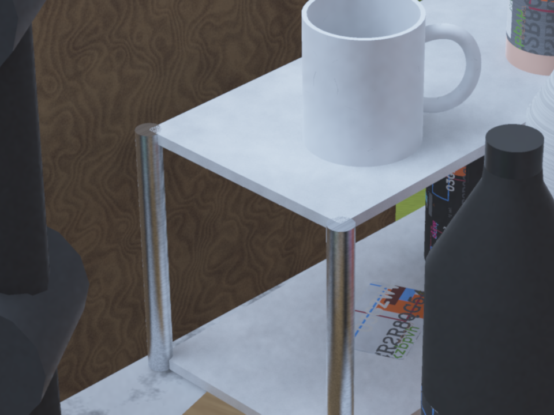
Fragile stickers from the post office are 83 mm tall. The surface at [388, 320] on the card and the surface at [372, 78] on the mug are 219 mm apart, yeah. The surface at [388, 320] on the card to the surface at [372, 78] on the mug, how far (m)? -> 0.219
